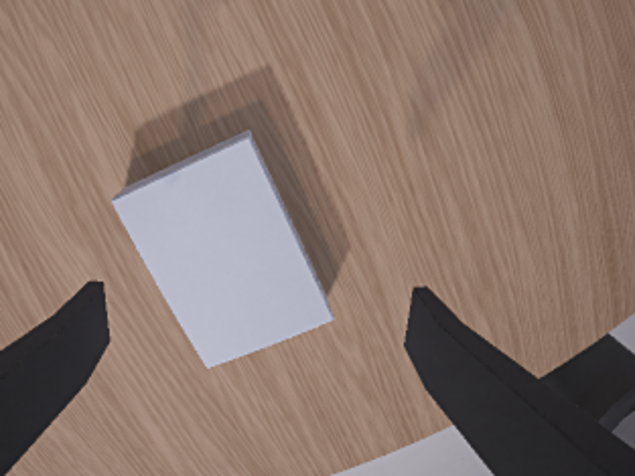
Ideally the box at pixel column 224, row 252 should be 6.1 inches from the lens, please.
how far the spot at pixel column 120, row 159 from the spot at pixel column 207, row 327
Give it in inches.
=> 3.2 inches
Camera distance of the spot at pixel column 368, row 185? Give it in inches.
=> 7.9 inches
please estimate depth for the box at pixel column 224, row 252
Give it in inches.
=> 7.1 inches
